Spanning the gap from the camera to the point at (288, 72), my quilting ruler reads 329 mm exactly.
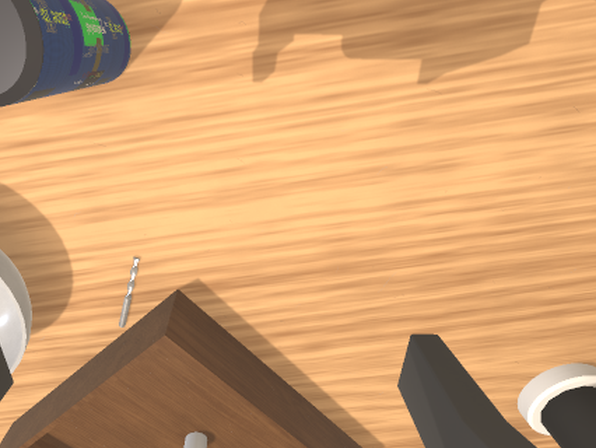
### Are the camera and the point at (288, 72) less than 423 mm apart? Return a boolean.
True

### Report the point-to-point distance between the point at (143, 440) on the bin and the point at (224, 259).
303 mm.

